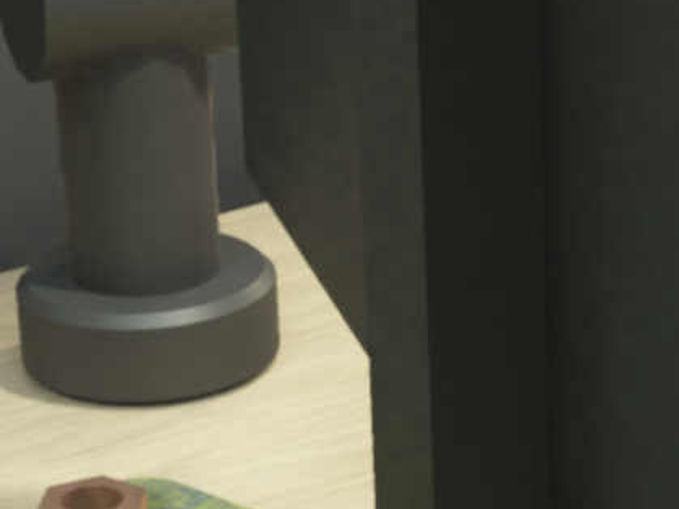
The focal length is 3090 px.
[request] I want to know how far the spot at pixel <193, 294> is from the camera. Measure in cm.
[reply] 108.2
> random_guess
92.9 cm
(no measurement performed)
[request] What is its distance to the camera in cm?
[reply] 108.2
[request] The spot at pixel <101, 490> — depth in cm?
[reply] 98
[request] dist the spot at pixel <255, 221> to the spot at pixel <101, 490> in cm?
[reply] 28.6
